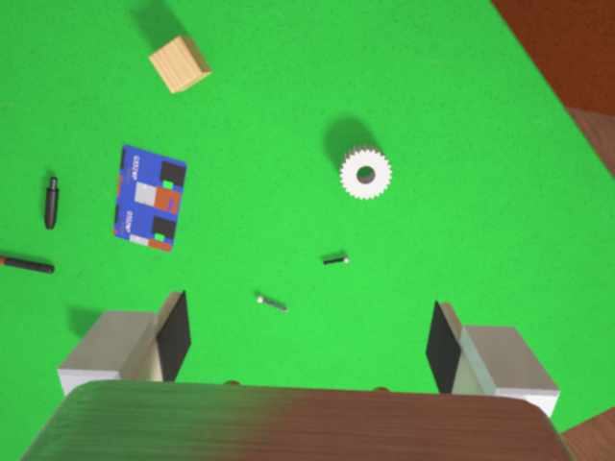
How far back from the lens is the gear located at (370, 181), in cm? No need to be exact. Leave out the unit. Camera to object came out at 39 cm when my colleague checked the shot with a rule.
39
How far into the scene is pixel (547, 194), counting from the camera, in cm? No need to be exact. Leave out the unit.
41
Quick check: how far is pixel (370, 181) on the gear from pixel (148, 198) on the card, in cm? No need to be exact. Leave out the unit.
24
